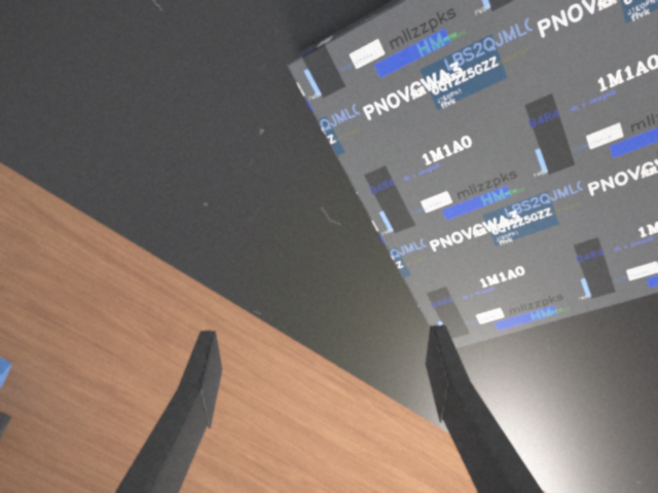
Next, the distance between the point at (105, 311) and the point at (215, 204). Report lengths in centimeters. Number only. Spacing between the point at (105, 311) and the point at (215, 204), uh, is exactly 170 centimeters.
170
